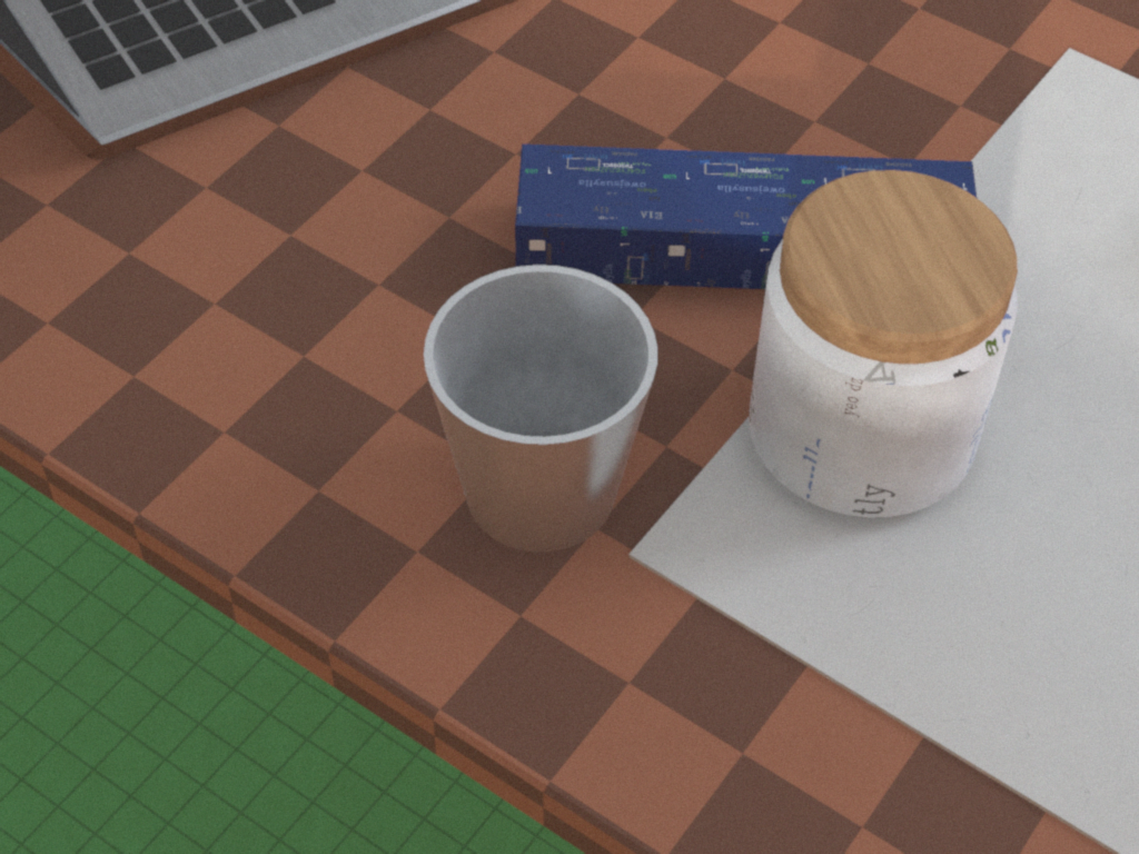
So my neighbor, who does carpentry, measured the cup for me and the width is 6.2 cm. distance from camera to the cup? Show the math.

Real span = 6.2 cm (your figure)
Edge pixels: (426, 371), (635, 437)
Apparent span = sqrt((635 - 426)**2 + (437 - 371)**2) = 219 px
Focal length ~ 1940 px
Distance = focal length * real span / apparent span = 1940 * 6.2 / 219 = 54.9 cm
